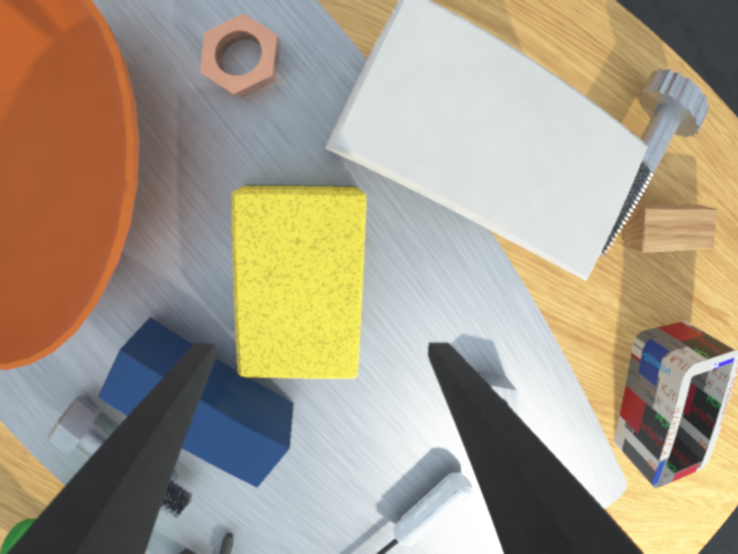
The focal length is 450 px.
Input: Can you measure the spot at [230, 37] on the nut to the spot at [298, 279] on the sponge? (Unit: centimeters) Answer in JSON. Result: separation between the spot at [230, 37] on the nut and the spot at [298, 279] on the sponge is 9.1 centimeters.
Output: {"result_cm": 9.1}
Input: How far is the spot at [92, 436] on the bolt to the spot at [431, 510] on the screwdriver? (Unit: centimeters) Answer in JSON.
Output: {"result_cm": 16.6}
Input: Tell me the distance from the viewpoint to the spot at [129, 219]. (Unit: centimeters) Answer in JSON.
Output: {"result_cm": 12.4}
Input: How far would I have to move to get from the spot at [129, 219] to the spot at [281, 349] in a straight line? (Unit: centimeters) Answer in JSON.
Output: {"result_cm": 7}
